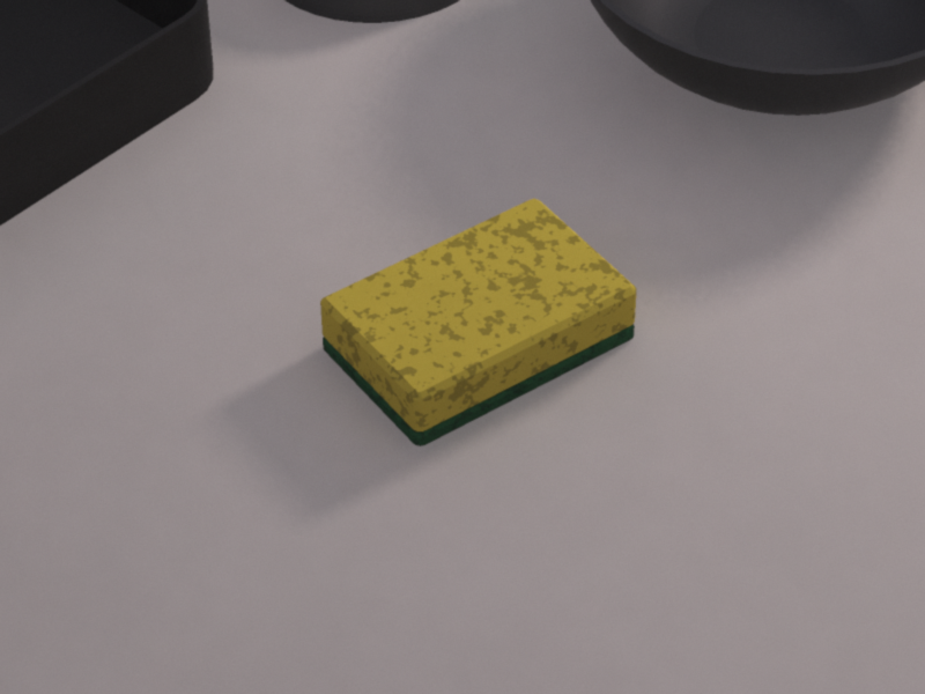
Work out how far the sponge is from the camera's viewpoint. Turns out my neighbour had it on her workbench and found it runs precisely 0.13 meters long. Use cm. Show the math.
Real size = 13.0 cm (given)
Edge pixels: (354, 381), (599, 256)
Size in pixels = sqrt((599 - 354)^2 + (381 - 256)^2) = 275 px
Focal length: about 2620 px
Depth = focal length * real size / size in pixels = 2620 * 13.0 / 275 = 123.9 cm
